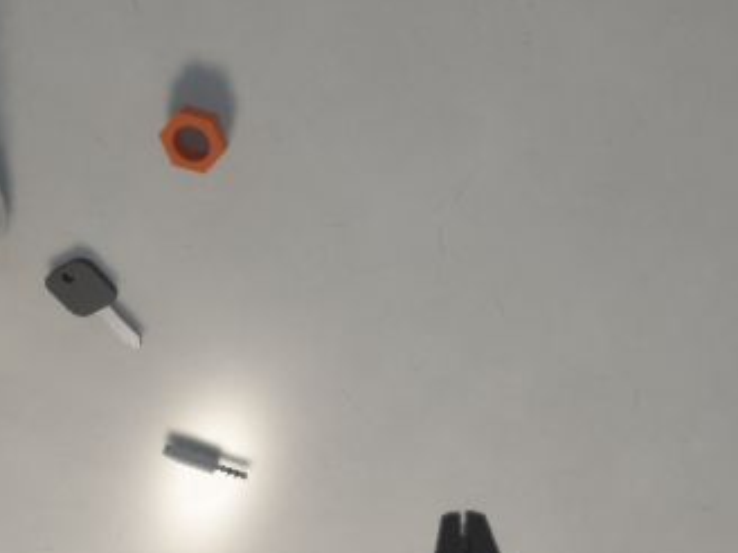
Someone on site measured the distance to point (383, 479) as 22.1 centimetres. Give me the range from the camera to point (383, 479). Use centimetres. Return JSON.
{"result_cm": 22.1}
